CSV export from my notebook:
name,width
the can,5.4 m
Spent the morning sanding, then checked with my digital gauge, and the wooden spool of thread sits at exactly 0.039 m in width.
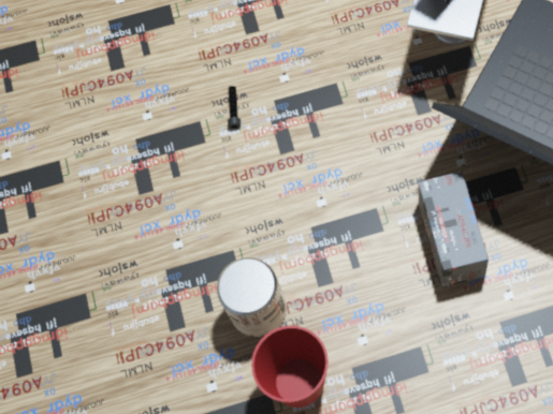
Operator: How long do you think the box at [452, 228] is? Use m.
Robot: 0.14 m
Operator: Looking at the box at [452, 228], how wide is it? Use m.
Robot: 0.07 m
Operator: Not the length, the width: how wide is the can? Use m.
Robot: Roughly 0.07 m. The 5.4 m figure must have the wrong number or unit.
